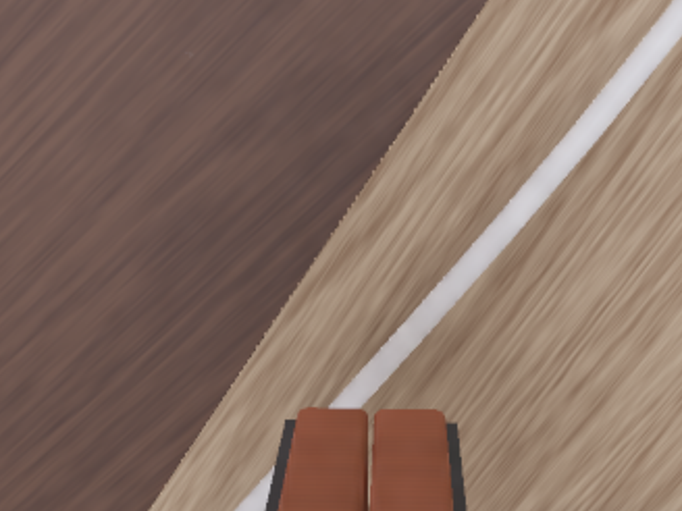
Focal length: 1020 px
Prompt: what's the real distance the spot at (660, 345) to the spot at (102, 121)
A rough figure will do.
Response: 0.13 m

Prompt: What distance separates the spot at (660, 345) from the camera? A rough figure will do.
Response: It's roughly 0.22 m from the lens.

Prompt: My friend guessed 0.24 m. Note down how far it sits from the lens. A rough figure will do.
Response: Roughly 0.22 m from the viewpoint.

